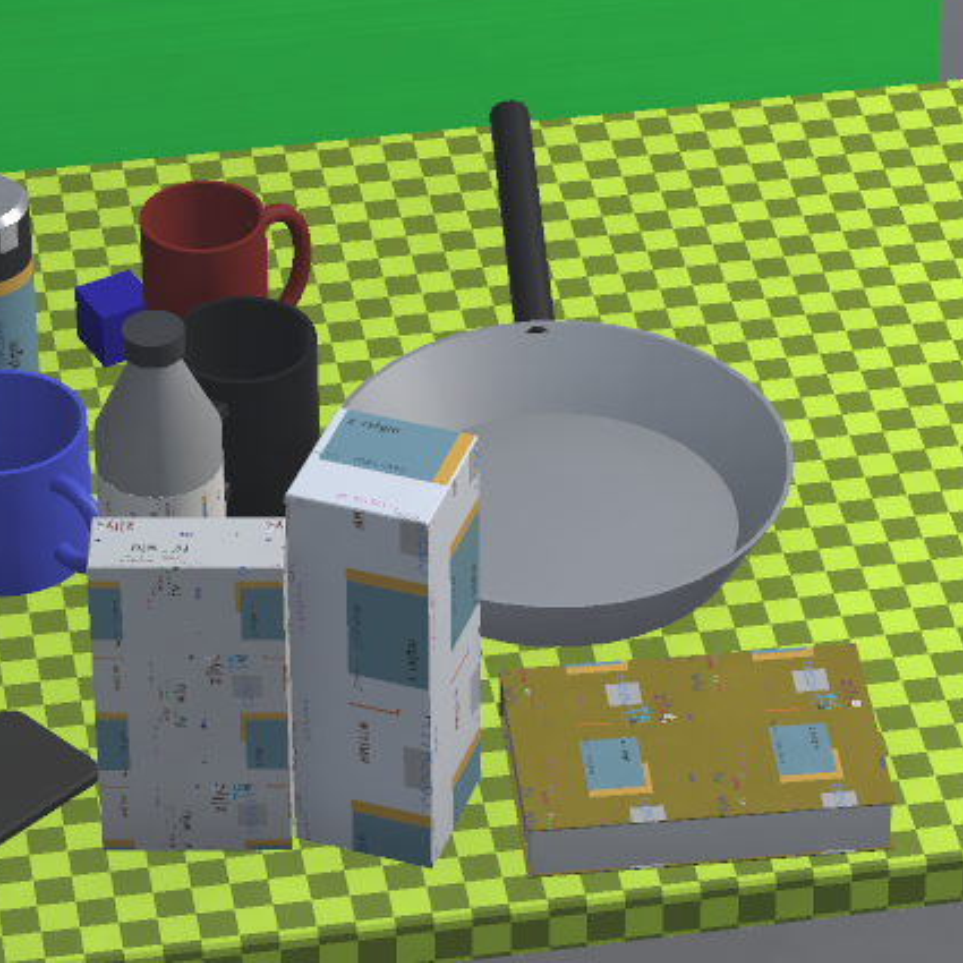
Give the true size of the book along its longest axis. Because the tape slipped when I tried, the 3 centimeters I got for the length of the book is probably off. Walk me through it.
Distance ≈ 268.2 cm
Endpoints: (510, 774), (879, 745)
Apparent span = √((879 − 510)² + (774 − 745)²) = 370 px
Focal length ≈ 5610 px
Real span = distance × apparent span ÷ focal length = 268.2 × 370 ÷ 5610 = 17.7 cm
